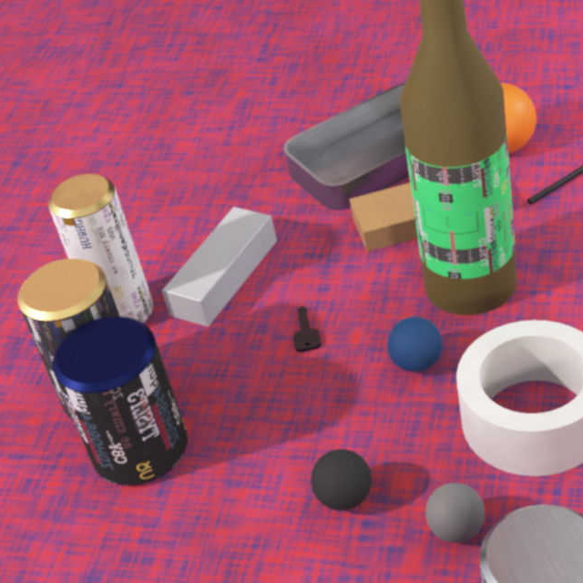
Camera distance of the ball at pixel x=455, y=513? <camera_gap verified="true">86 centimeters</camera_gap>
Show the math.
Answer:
Depth = 86.0 cm (given)
No estimate is needed, so the answer is 86.0 cm.
